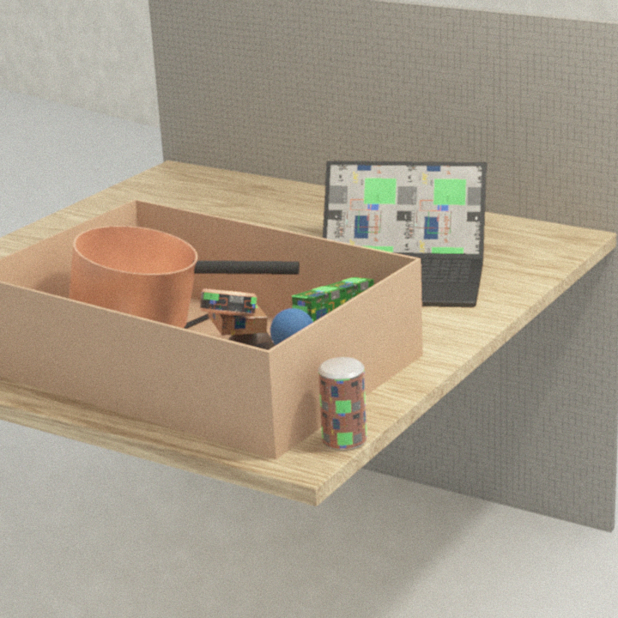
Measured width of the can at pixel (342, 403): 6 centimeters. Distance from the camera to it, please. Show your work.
Actual size ≈ 6.0 cm, as given
Endpoints: (320, 404), (365, 402)
Size in pixels = √((365 - 320)² + (404 - 402)²) = 45 px
Focal length ≈ 1520 px
Distance from the camera = focal length · actual size / size in pixels = 1520 · 6.0 / 45 = 202.7 cm
